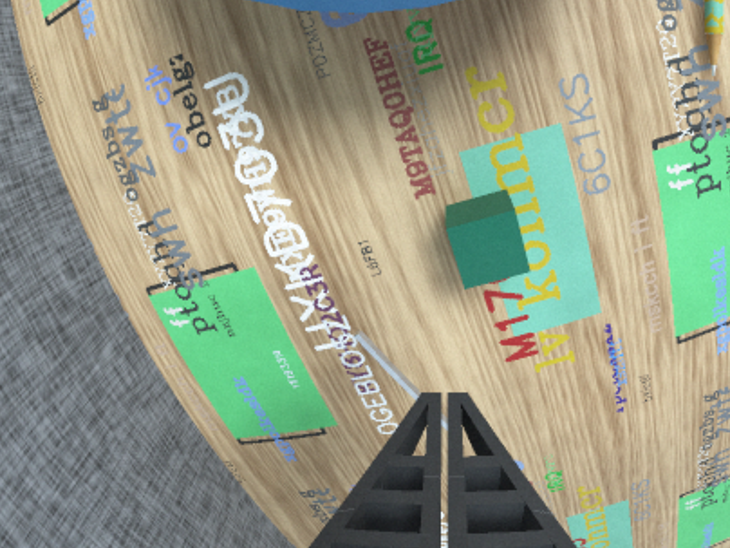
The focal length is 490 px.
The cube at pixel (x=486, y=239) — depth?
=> 14.6 cm.
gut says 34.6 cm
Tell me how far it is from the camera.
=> 14.6 cm.
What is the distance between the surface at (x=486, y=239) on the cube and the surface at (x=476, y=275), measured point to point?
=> 1.3 cm.
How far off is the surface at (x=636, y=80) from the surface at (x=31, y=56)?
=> 24.3 cm.
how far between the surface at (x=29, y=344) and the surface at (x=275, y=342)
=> 42.7 cm.
